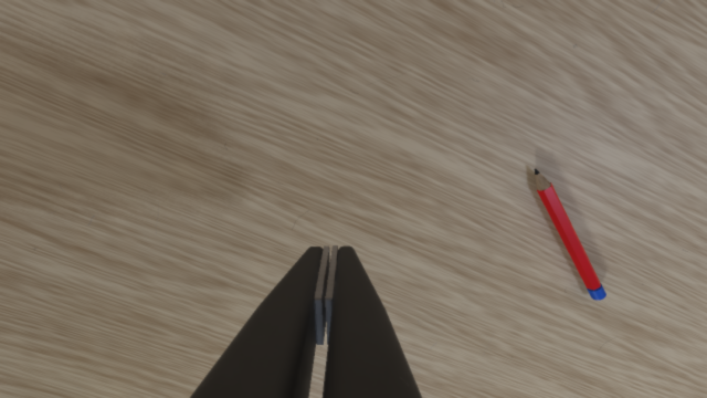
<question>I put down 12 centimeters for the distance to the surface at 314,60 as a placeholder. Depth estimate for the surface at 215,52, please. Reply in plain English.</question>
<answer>It's about 17 centimeters away.</answer>
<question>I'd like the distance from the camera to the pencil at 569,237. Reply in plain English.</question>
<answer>20 centimeters.</answer>
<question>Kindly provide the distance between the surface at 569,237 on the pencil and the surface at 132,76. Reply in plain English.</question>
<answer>approx 25 centimeters</answer>
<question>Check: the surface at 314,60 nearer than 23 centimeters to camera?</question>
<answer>Yes</answer>
